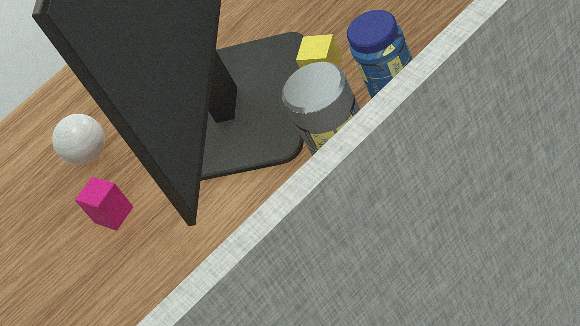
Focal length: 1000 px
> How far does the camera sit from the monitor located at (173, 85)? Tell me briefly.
106.2 cm.
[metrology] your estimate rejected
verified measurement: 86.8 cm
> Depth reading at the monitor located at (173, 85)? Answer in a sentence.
No need to estimate: it's 86.8 cm.
